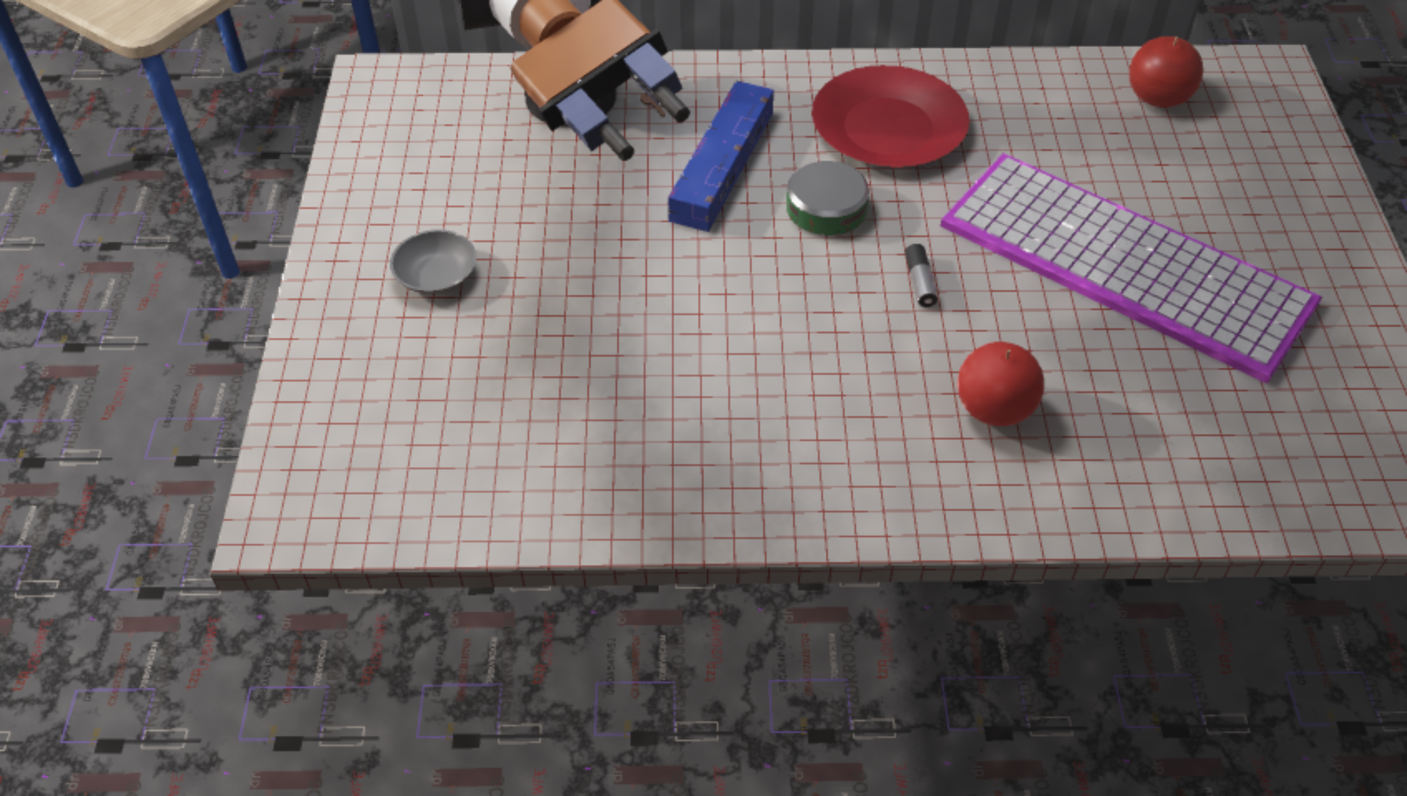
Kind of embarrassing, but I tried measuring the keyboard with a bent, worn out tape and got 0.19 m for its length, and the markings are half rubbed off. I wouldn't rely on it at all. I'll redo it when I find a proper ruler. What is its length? 0.36 m
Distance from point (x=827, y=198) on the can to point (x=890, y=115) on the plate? 0.19 m
